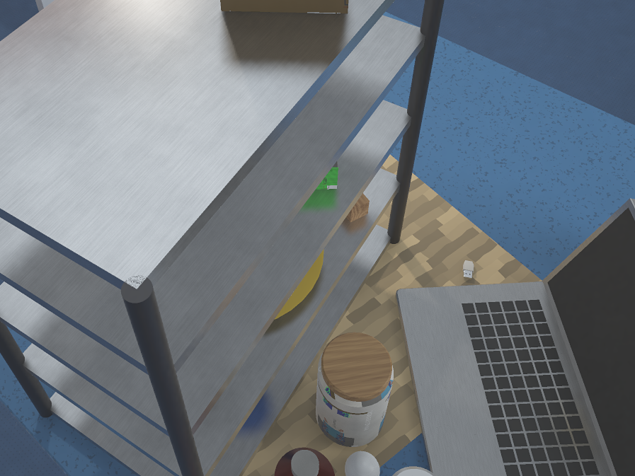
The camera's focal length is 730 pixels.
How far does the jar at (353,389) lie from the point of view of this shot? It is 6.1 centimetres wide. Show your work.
Actual size = 6.1 cm (your figure)
Edges: (317, 387), (390, 391)
Apparent size = sqrt((390 - 317)**2 + (391 - 387)**2) = 73 px
Depth = focal length * actual size / apparent size = 730 * 6.1 / 73 = 61.0 cm
